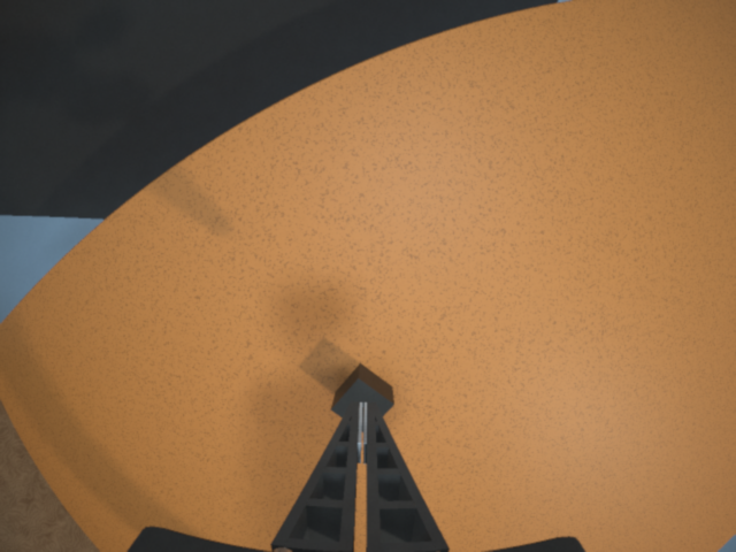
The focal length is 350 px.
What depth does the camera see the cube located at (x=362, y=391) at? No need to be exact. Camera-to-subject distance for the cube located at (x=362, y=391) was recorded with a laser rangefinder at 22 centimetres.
22 centimetres
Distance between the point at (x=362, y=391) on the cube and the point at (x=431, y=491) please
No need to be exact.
13 centimetres
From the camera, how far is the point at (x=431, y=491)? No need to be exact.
26 centimetres
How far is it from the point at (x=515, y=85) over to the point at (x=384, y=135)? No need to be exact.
11 centimetres
